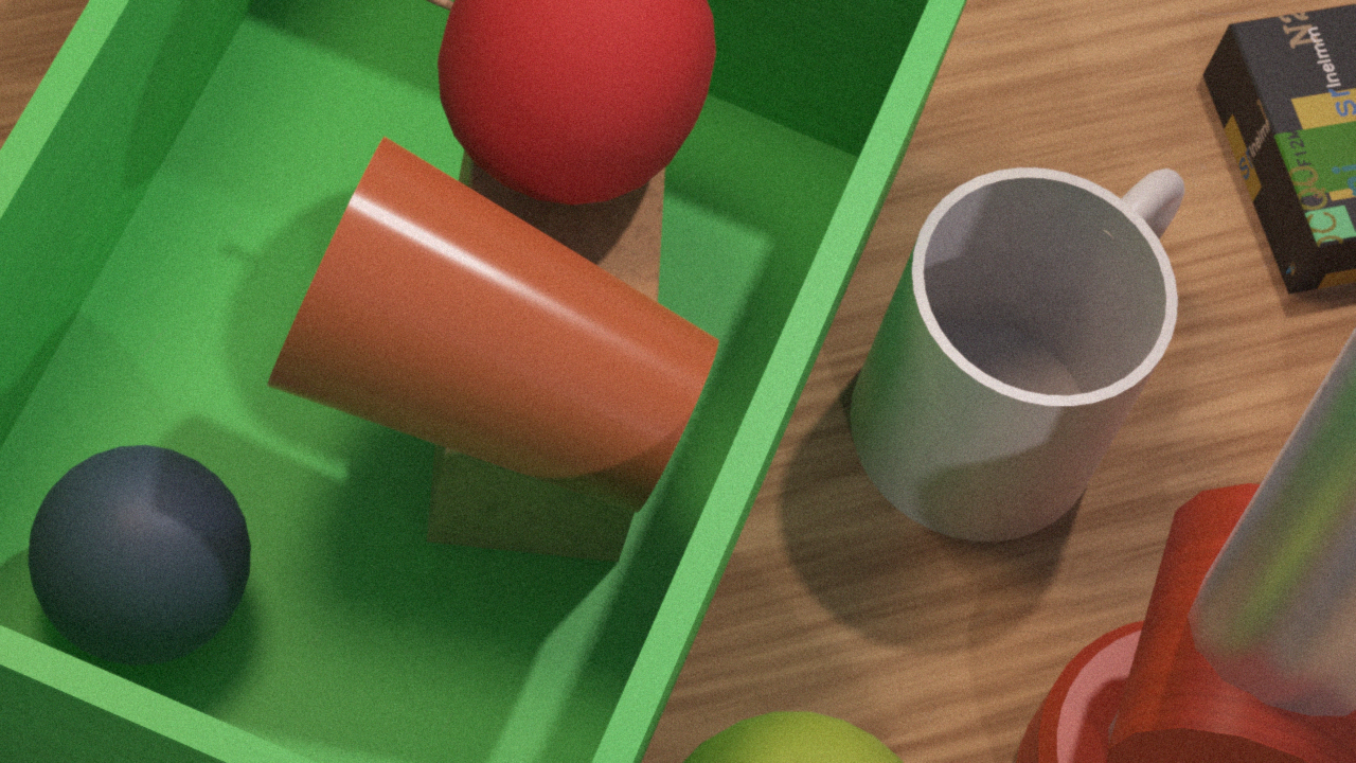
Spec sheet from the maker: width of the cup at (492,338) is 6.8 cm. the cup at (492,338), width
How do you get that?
Real span = 6.8 cm, as given
There's nothing to calculate: the width is 6.8 cm.
